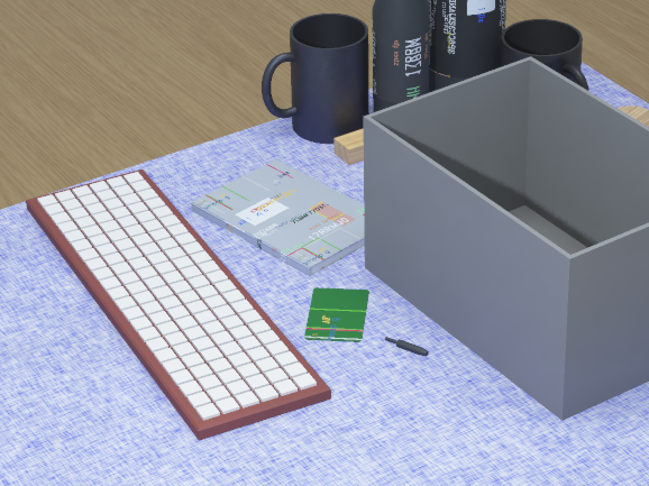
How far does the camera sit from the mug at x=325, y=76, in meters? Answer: 2.34 m.
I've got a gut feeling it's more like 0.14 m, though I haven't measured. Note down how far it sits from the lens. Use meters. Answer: 2.34 m.
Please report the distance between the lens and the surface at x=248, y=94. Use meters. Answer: 4.27 m.
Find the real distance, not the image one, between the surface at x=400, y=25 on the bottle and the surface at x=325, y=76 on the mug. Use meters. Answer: 0.1 m.
